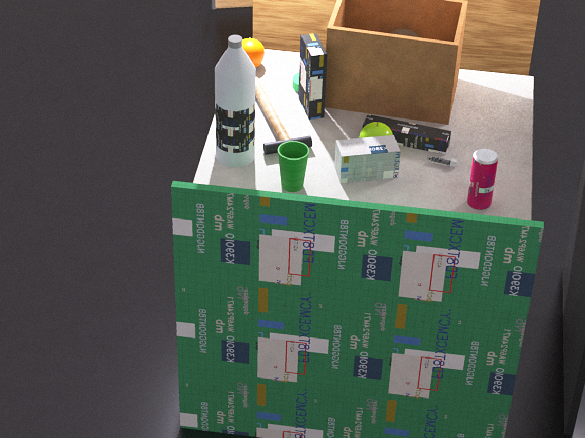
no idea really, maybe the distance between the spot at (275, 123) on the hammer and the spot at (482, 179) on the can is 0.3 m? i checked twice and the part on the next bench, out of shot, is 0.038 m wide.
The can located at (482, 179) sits 2.9 m from the camera.
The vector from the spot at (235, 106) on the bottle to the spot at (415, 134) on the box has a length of 0.4 m.
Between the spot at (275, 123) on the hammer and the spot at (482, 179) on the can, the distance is 0.5 m.
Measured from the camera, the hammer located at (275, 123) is 3.2 m away.
